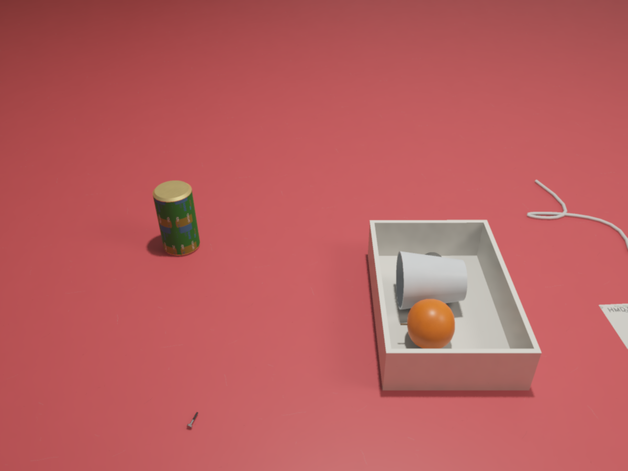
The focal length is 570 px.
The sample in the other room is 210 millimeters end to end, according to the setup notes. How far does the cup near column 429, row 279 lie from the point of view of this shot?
858 millimeters
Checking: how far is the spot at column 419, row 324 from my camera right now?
804 millimeters
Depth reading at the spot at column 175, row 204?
964 millimeters
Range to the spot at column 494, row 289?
915 millimeters
